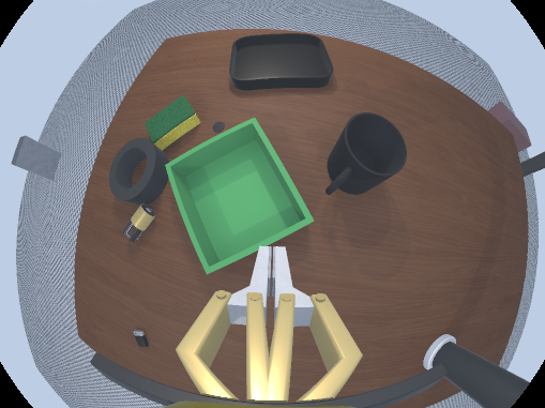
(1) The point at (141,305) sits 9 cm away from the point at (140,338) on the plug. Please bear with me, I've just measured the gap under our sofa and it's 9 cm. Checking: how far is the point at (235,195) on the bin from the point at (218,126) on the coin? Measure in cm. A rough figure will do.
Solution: 17
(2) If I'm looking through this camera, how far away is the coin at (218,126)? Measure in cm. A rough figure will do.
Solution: 41
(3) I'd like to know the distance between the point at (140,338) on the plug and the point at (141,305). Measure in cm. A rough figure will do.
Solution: 9
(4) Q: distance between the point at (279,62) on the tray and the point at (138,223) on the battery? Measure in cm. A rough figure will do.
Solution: 54
